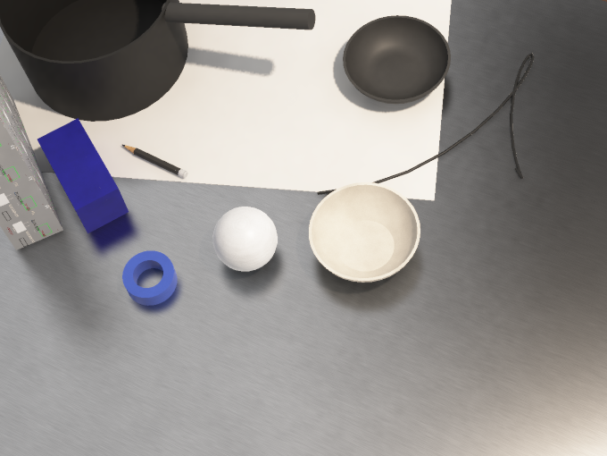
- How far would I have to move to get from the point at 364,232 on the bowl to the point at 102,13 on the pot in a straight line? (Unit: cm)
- Approximately 44.3 centimeters
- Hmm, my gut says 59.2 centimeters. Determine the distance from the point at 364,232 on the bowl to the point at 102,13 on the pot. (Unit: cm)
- Approximately 44.3 centimeters
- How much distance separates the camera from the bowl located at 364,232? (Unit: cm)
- Approximately 117.2 centimeters
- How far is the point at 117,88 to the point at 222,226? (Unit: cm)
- Approximately 22 centimeters
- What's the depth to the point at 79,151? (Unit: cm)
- Approximately 119.3 centimeters
